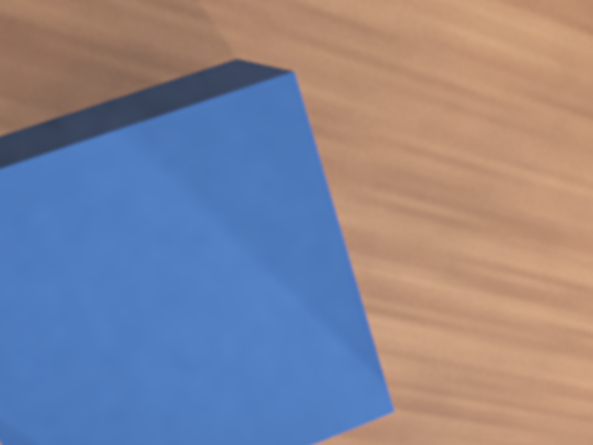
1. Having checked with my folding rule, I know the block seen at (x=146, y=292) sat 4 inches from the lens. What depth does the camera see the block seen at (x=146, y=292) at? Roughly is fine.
4 inches
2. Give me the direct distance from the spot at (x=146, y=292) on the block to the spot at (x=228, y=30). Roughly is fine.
about 3 inches
